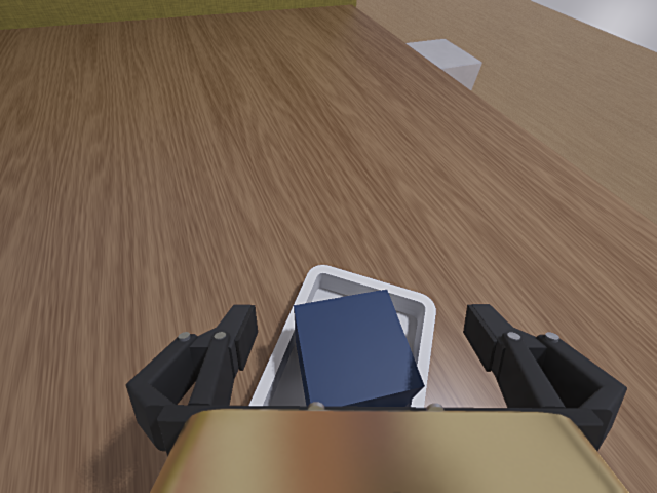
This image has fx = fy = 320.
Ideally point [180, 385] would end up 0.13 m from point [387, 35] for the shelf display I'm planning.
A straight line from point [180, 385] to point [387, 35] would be 0.76 m long.
